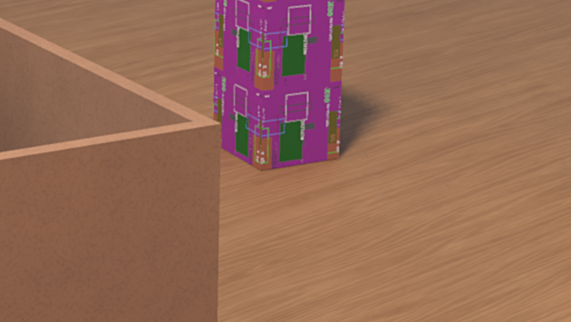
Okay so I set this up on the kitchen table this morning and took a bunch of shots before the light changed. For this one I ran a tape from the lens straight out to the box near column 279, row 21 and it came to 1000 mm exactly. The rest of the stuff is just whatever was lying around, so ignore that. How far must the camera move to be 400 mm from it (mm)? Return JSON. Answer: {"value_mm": 600}
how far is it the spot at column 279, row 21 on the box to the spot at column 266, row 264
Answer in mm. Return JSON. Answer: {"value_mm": 179}
